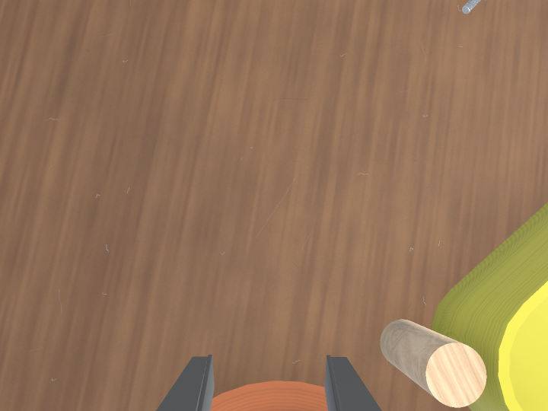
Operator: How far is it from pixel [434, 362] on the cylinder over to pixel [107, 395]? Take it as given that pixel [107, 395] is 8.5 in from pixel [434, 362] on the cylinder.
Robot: 8.5 in
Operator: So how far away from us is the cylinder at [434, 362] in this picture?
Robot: 8.7 in
